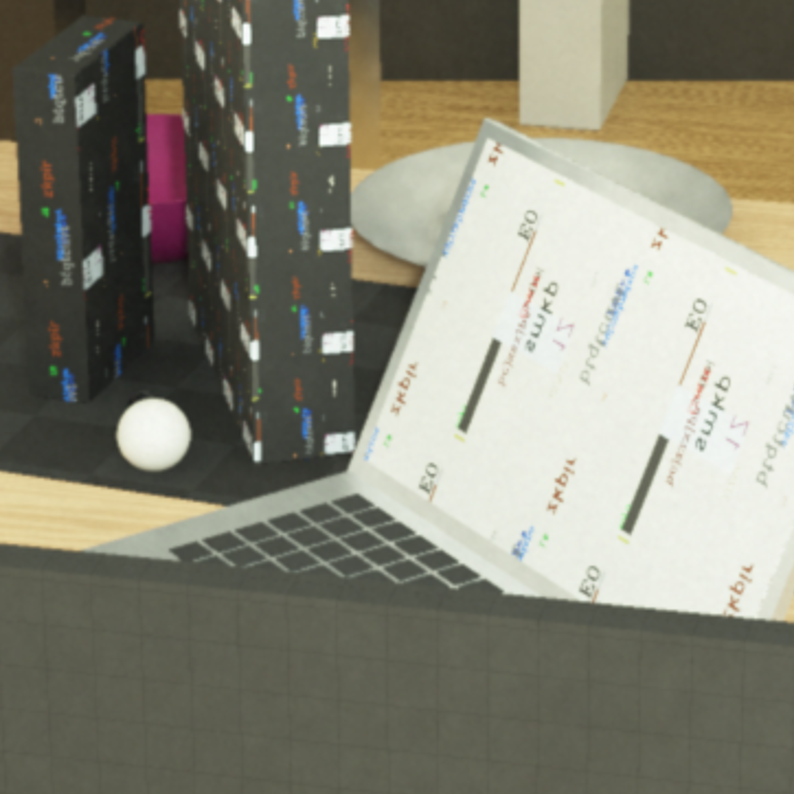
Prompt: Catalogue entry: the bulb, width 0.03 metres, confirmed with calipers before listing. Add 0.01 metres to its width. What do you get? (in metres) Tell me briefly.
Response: That would be 0.04 metres.

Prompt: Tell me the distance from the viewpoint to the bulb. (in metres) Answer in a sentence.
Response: Seen from the camera, the bulb lies at a depth of 1.69 metres.

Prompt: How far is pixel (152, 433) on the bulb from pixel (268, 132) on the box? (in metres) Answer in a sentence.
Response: Taking depth into account, pixel (152, 433) on the bulb and pixel (268, 132) on the box are 0.15 metres apart.

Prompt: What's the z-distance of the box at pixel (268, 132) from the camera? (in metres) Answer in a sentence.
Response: The camera sees the box at pixel (268, 132) at a depth of 1.65 metres.

